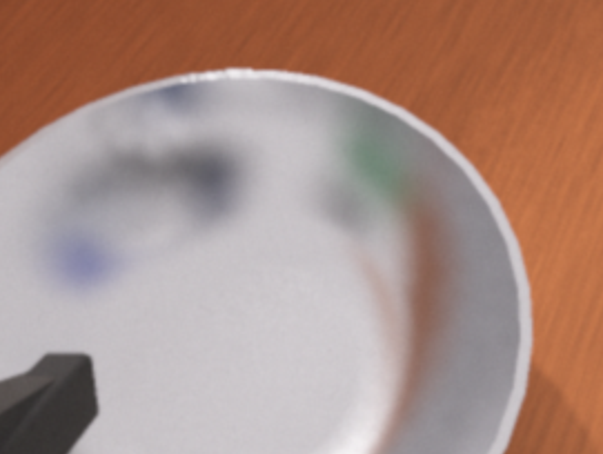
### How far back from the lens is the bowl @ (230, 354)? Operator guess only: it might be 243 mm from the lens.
253 mm

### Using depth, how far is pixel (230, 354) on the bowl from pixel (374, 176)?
72 mm

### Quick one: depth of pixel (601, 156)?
280 mm

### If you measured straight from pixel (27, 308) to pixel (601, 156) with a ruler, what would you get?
197 mm

